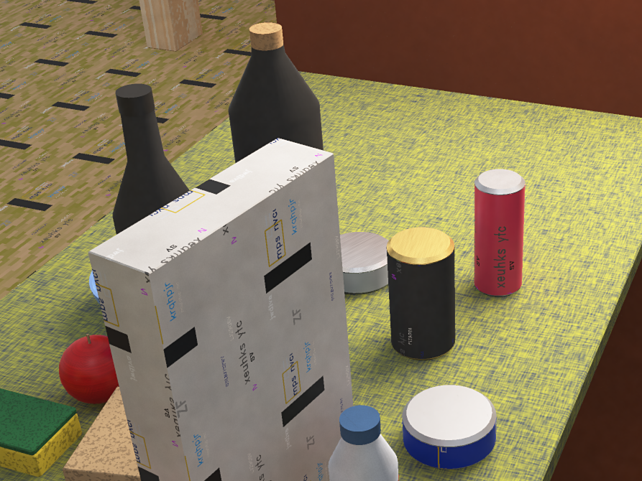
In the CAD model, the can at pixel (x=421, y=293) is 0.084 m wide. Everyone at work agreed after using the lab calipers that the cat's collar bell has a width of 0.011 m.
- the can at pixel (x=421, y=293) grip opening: 0.084 m.
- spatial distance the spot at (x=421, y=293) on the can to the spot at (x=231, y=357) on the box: 0.41 m.
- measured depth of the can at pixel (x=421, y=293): 1.375 m.
